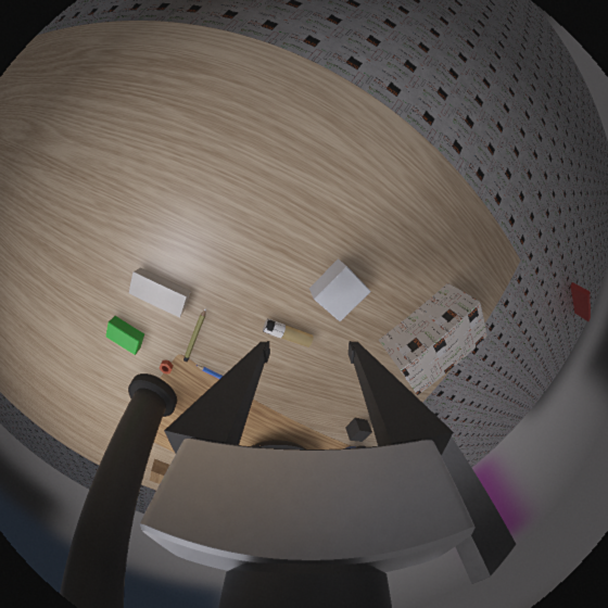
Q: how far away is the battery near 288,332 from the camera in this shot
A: 29.6 centimetres
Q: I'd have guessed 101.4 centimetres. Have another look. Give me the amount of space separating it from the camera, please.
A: 29.6 centimetres
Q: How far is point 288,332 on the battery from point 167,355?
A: 18.8 centimetres
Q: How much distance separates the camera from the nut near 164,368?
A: 30.8 centimetres
